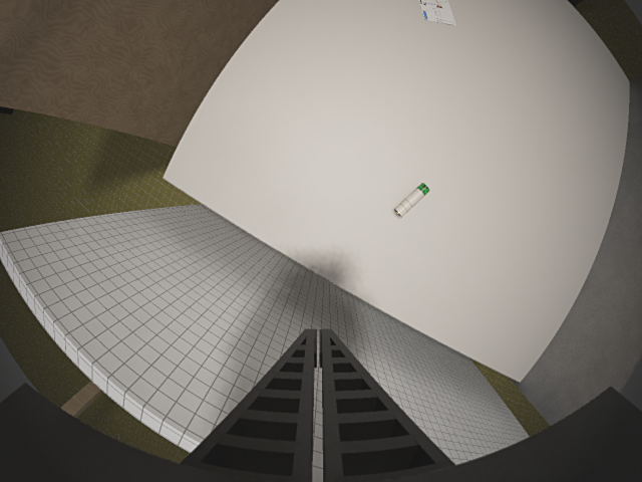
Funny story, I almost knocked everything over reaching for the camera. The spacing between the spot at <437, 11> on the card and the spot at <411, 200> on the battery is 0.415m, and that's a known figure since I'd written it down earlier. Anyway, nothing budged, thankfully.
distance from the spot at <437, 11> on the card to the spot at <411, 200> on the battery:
0.415m
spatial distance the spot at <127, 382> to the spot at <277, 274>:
0.412m
